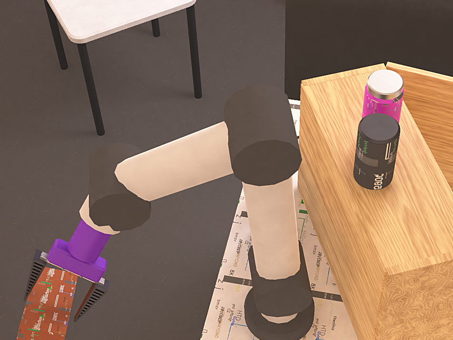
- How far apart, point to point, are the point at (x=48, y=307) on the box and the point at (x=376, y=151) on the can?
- About 0.62 m, straight-line.
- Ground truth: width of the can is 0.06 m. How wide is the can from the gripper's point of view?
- It's 0.06 m.
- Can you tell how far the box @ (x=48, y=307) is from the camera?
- 1.41 m.
